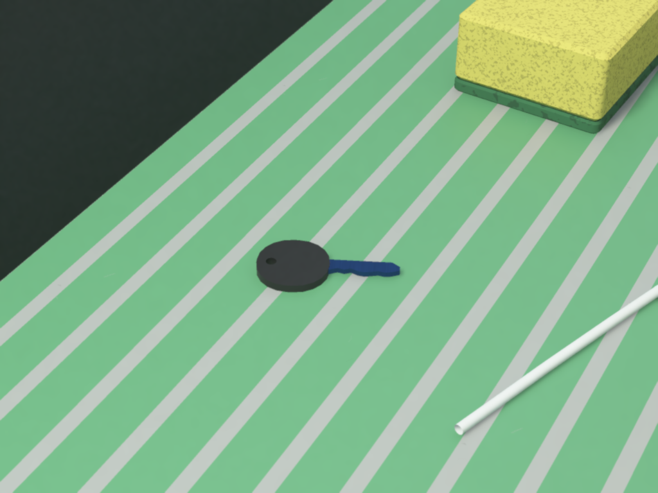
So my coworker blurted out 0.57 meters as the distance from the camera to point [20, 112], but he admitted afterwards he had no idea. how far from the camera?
Somewhere near 0.709 meters.
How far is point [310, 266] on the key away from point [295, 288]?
approx 0.012 meters
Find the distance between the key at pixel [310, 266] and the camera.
Close to 0.484 meters.
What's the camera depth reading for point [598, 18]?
Around 0.562 meters.
